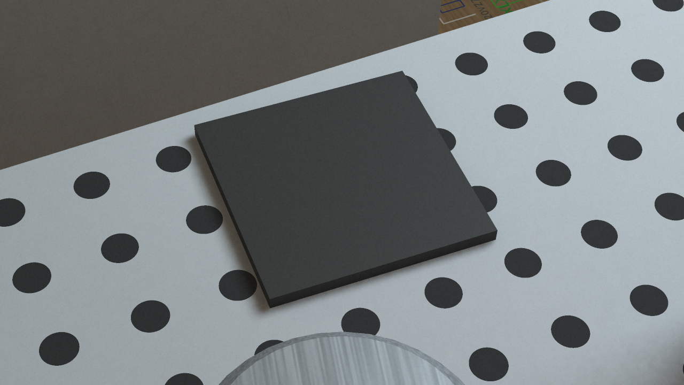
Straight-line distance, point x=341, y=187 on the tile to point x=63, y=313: 11.2 centimeters.
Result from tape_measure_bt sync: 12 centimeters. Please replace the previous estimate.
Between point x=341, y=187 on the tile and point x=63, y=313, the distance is 12 centimeters.
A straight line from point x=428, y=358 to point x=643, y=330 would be 17.3 centimeters long.
